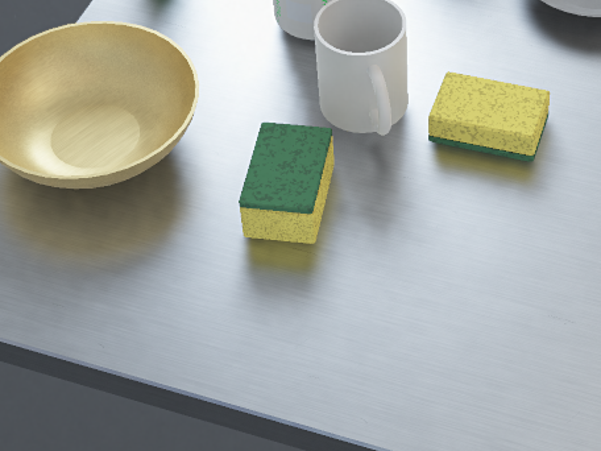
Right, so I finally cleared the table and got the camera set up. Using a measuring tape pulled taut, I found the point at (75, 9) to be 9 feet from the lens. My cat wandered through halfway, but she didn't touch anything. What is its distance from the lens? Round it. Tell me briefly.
Using the given value, 9 feet.
